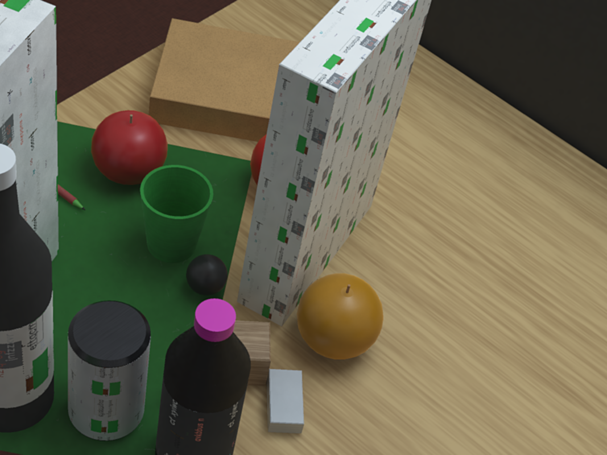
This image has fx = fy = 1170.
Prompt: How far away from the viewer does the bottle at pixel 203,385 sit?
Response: Roughly 0.886 metres.

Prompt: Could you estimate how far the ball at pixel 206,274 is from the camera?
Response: Roughly 1.105 metres.

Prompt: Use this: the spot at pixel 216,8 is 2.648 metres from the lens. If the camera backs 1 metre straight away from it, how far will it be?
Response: 3.648 metres.

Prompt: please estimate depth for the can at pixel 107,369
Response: Roughly 0.927 metres.

